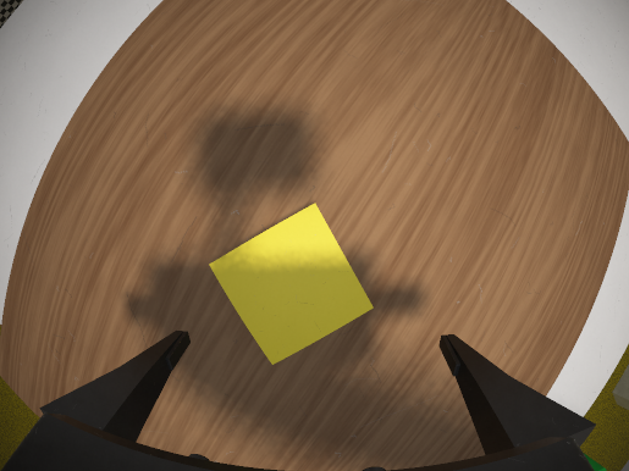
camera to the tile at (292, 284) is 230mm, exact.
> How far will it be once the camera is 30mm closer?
200mm
